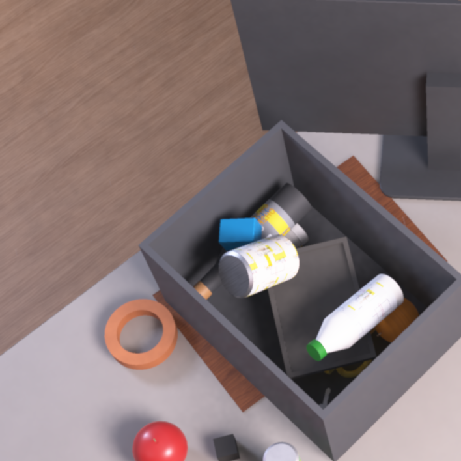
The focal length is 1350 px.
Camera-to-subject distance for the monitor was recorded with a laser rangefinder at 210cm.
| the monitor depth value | 210cm |
